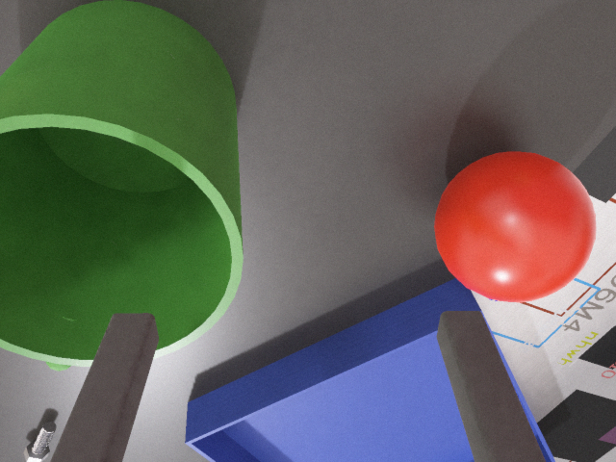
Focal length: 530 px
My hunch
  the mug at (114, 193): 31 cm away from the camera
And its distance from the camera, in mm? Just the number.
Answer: 231
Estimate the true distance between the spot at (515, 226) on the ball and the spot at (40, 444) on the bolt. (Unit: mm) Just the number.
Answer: 301
